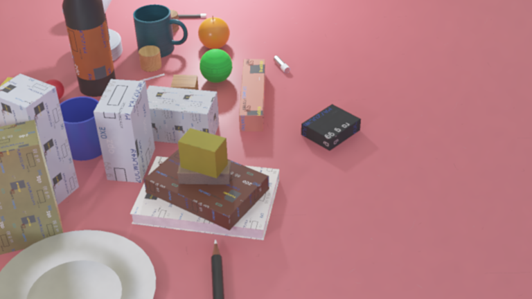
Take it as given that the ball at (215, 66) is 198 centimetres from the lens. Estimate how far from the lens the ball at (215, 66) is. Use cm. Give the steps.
Depth = 198.0 cm, as given
No estimate is needed, so the answer is 198.0 cm.
